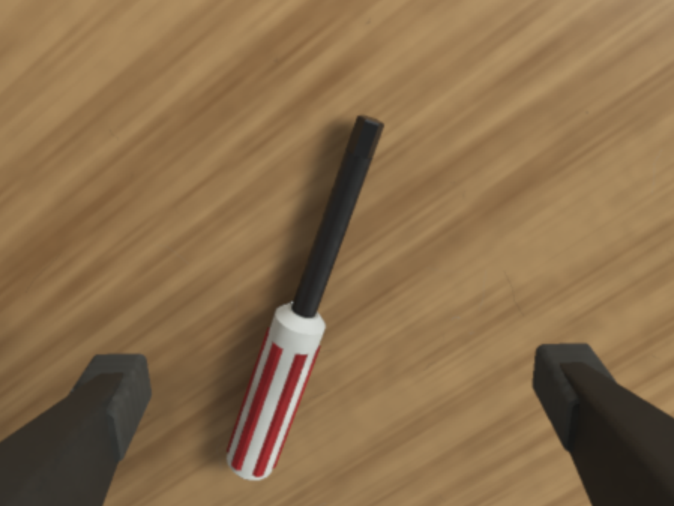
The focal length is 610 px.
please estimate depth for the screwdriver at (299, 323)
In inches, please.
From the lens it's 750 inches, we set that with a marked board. 750 inches can't be right. It looks like about 7.1 inches.
